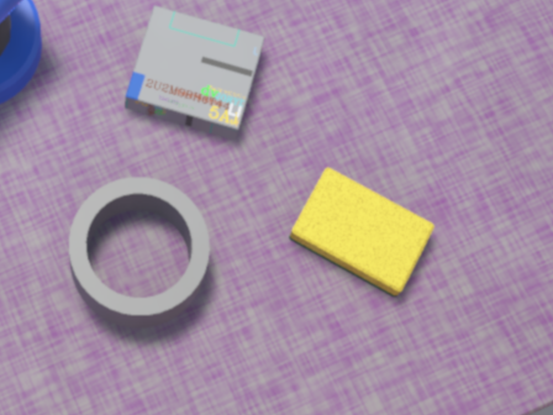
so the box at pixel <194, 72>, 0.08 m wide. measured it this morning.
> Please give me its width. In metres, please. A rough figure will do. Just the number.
0.08
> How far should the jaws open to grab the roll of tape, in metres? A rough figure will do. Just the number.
0.09
